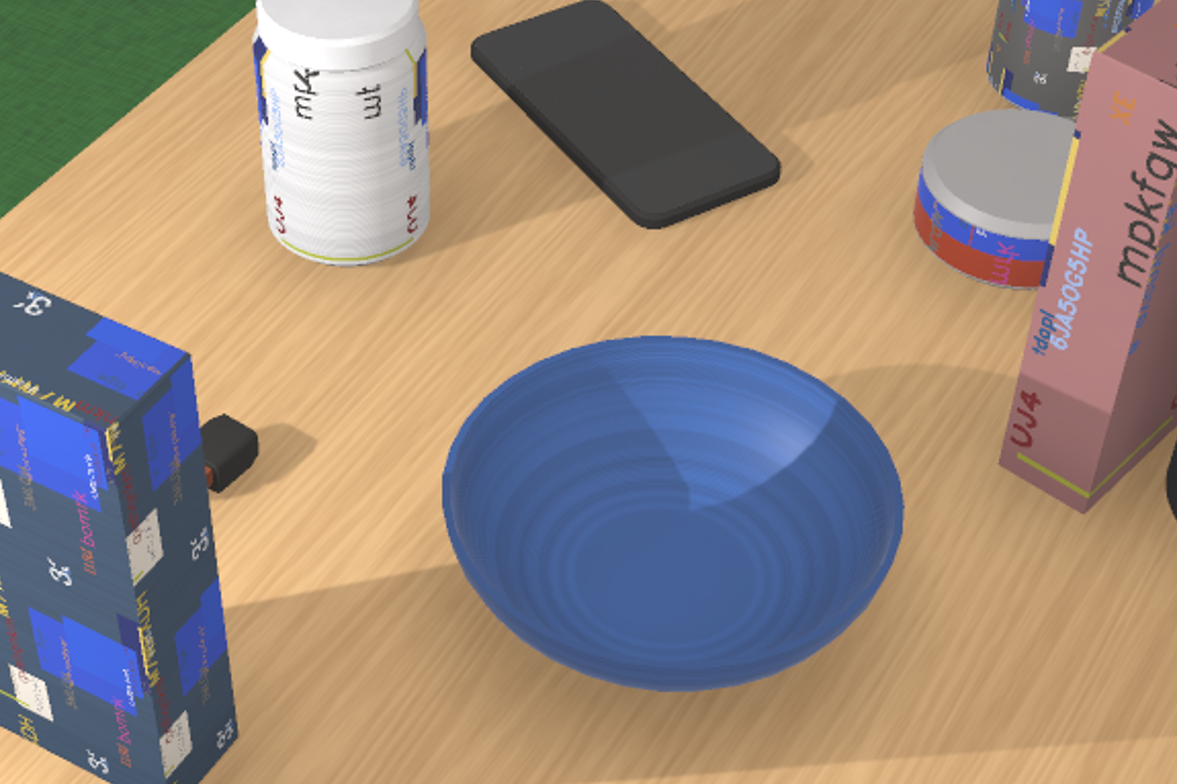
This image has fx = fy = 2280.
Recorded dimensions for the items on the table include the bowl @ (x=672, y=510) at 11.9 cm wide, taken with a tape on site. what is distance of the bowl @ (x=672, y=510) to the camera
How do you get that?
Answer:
Real size = 11.9 cm (given)
Edge pixels: (445, 513), (903, 513)
Size in the image = 903 - 445 = 458 px
Distance from the camera = focal length * real size / size in the image = 2280 * 11.9 / 458 = 59.2 cm
